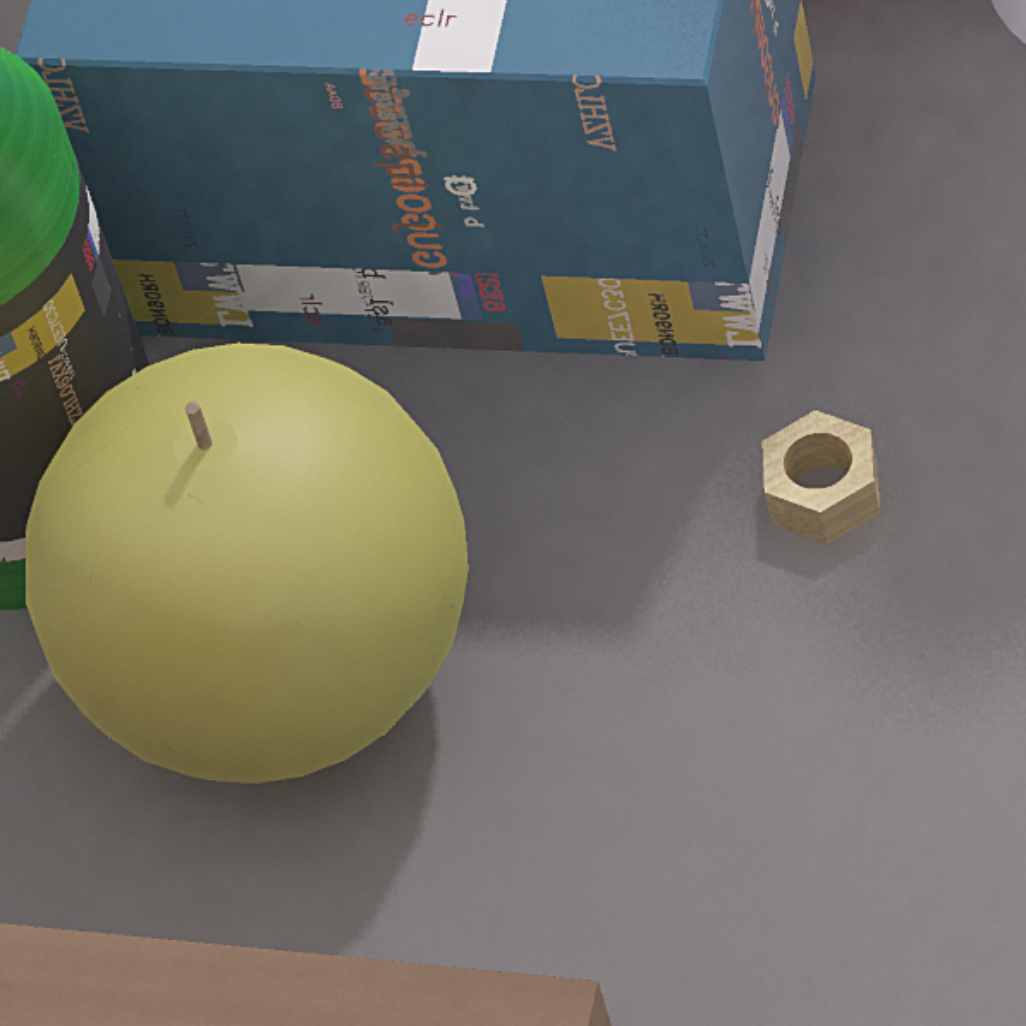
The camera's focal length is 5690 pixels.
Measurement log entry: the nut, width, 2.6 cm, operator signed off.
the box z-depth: 128.6 cm
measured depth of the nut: 133.2 cm
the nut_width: 2.6 cm
